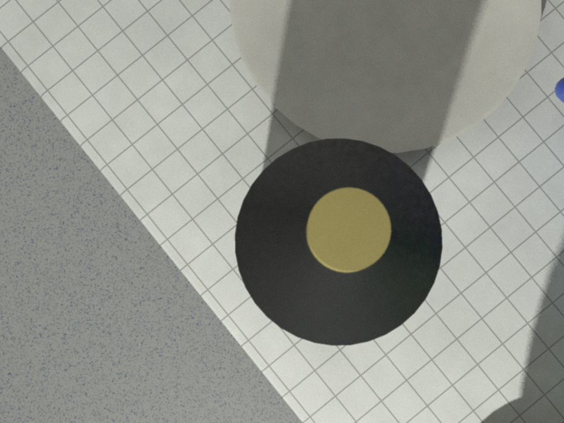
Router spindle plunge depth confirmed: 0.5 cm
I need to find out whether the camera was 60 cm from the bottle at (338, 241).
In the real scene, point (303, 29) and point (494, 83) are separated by 12.1 cm, point to point.
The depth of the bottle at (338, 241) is 44.1 cm.
